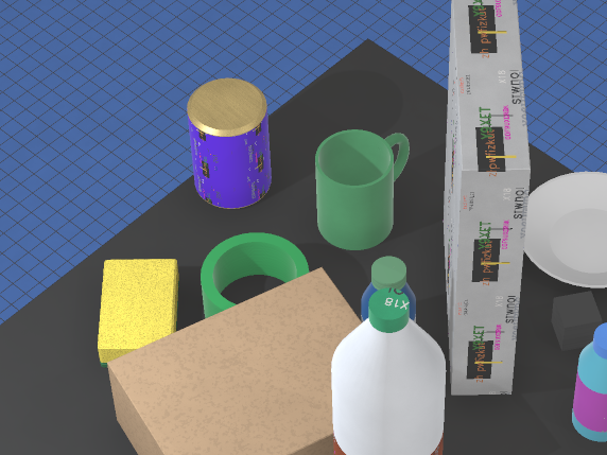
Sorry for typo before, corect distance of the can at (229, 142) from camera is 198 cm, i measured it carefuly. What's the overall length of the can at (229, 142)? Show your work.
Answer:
Distance from the camera = 198.0 cm (your figure)
Edge pixels: (224, 78), (234, 208)
Size in pixels = sqrt((234 - 224)**2 + (208 - 78)**2) = 130 px
Focal length ~ 2100 px
True size = distance from the camera * size in pixels / focal length = 198.0 * 130 / 2100 = 12.3 cm
